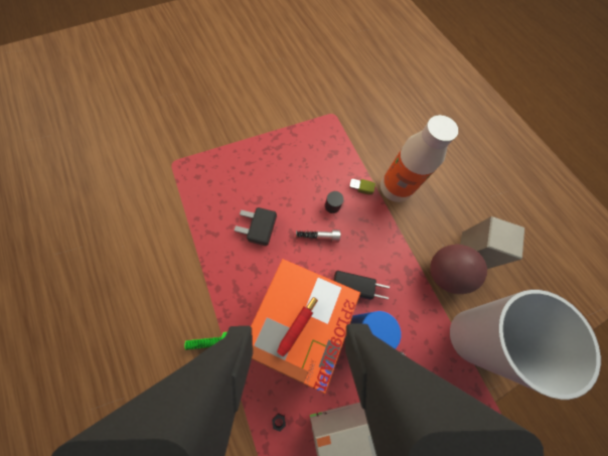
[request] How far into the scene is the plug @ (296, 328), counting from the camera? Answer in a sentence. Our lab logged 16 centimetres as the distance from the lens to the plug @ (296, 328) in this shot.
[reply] Relative to the camera, the plug @ (296, 328) sits at a depth of 16 centimetres.
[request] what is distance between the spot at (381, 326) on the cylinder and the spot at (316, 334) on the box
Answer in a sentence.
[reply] The straight-line distance between the spot at (381, 326) on the cylinder and the spot at (316, 334) on the box is 4.1 centimetres.
